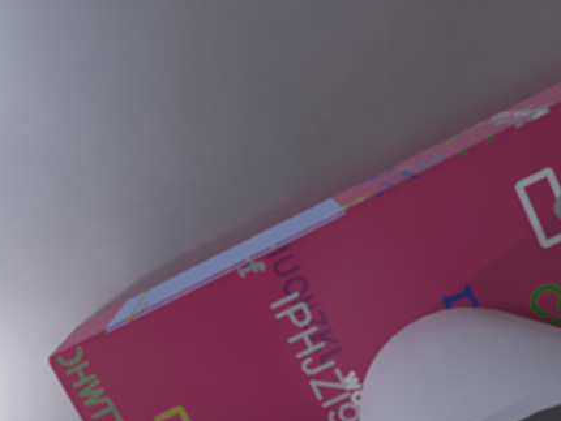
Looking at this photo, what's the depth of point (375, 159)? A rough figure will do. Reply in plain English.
Estimated at 21 centimeters.
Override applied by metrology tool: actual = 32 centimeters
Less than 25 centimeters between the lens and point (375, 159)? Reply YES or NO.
NO
